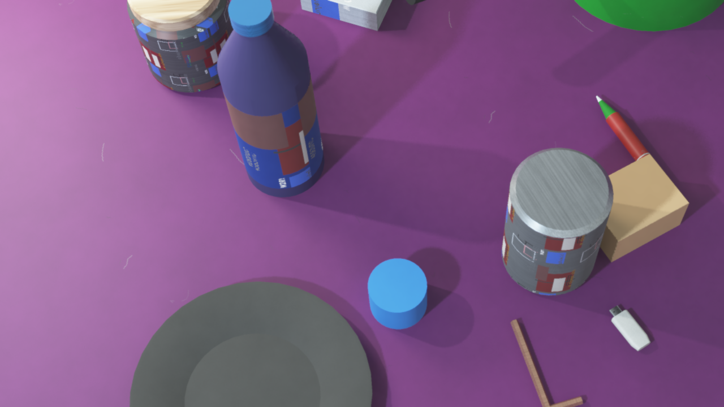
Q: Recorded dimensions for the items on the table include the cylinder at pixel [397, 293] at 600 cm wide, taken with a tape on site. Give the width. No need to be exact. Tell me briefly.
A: Roughly 4 cm. The 600 cm figure must have the wrong number or unit.
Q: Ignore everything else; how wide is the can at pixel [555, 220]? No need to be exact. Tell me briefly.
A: 7 cm or so.
